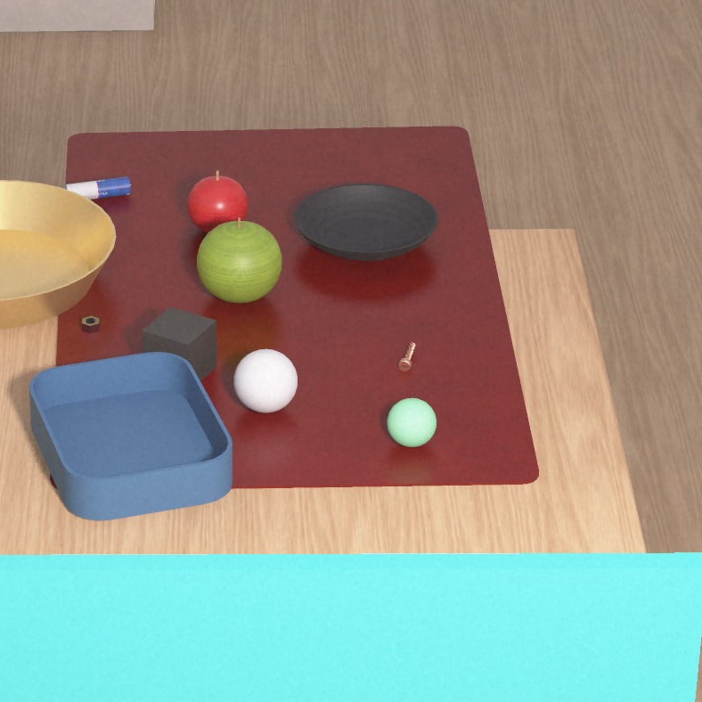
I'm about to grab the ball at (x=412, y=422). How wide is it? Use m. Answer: Approximately 0.04m.
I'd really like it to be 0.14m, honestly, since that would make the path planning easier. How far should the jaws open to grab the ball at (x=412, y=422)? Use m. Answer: Approximately 0.04m.
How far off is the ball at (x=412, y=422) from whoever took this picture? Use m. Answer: Approximately 2.48m.
